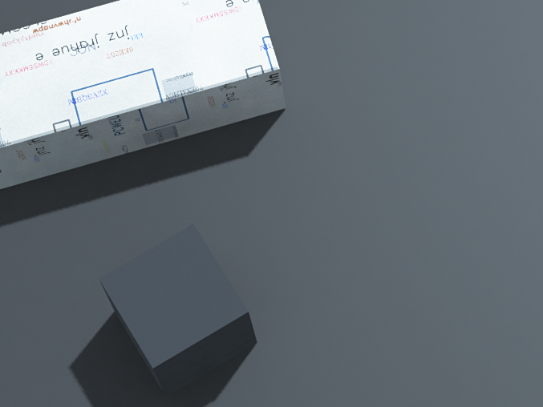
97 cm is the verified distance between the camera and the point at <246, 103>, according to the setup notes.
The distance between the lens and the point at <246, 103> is 97 cm.
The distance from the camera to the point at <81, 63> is 95.1 cm.
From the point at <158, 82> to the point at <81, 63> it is 3.7 cm.
